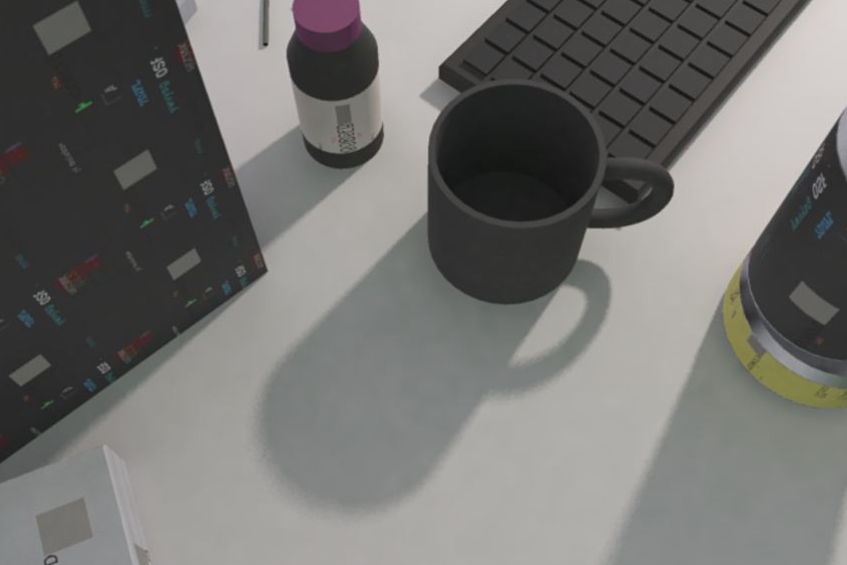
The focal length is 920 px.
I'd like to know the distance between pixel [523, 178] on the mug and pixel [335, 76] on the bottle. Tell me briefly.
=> approx 11.6 cm
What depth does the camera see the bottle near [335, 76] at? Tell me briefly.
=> 42.3 cm.
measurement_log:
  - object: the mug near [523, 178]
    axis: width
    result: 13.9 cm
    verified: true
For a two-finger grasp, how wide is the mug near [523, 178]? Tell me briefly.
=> 13.9 cm wide.
